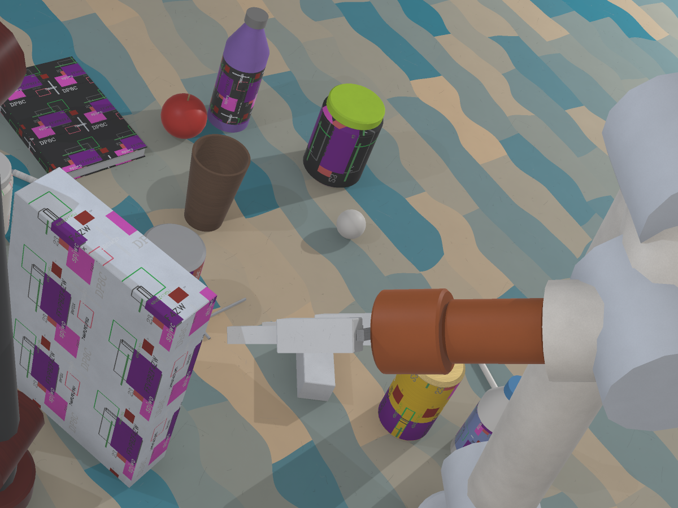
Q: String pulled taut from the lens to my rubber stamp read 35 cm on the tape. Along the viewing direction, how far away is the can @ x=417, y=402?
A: The can @ x=417, y=402 sits about 118.8 cm away.
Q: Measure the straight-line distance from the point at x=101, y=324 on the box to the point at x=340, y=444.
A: roughly 36.2 cm
